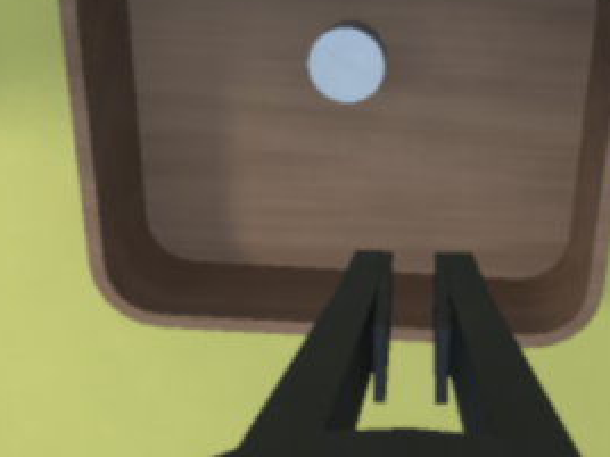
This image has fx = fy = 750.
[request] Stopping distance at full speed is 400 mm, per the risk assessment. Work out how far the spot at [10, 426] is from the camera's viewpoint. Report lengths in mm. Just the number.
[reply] 368
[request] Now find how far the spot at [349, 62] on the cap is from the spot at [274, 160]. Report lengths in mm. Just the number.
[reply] 55
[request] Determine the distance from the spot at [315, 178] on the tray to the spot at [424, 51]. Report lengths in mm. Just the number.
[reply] 65
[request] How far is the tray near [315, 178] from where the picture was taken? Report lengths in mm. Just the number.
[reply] 288
